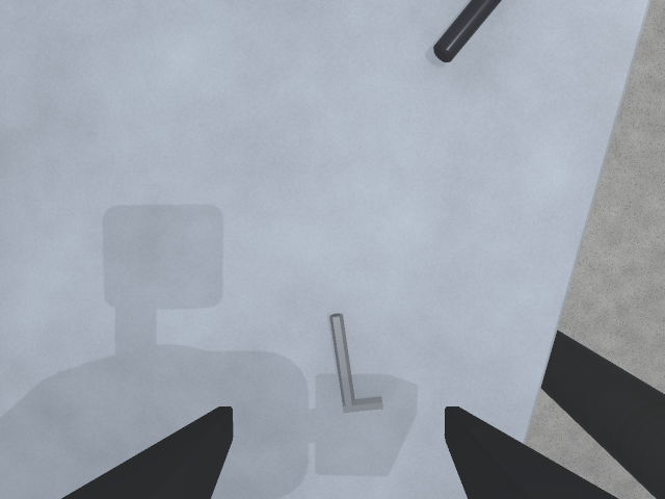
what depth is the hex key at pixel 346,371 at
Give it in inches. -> 5.7 in
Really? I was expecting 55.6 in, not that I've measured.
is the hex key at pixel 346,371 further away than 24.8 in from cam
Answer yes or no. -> No
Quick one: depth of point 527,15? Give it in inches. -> 5.1 in
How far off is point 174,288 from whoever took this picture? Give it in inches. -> 5.8 in
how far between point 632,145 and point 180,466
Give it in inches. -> 49.4 in
